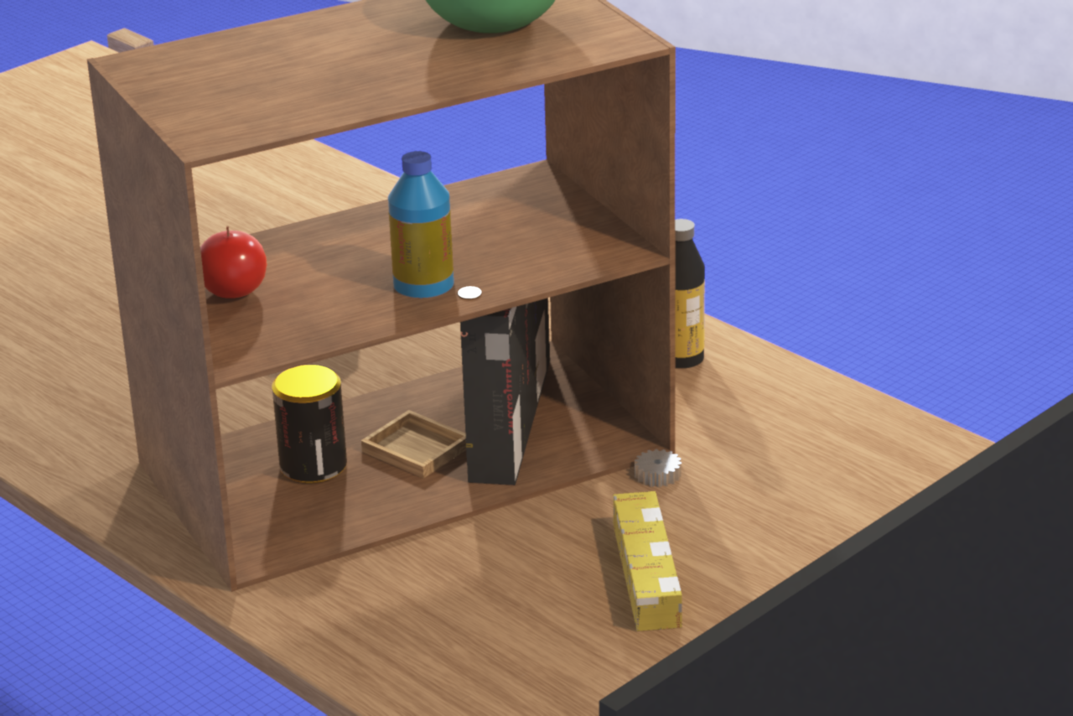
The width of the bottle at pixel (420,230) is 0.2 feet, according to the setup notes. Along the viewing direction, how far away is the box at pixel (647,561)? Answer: 8.1 feet
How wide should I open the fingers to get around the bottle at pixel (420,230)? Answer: 0.2 feet
